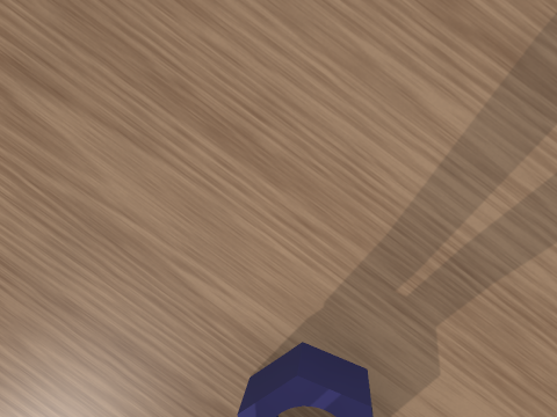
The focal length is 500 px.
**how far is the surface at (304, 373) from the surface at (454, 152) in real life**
About 6.3 centimeters apart.

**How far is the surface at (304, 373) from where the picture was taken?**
Estimated at 11.9 centimeters.

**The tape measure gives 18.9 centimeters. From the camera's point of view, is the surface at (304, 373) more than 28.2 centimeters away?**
no

